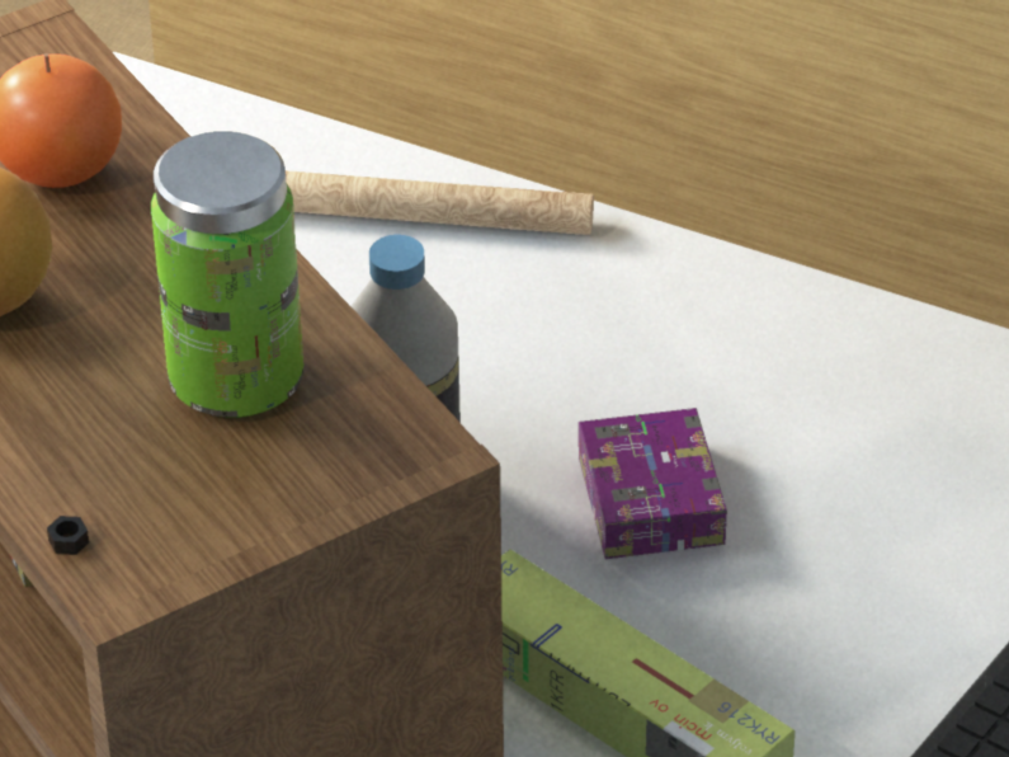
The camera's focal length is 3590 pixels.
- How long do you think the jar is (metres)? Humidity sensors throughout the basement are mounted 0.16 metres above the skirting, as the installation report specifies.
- 0.13 metres
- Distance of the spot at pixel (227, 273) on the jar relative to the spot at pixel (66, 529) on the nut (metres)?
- 0.14 metres
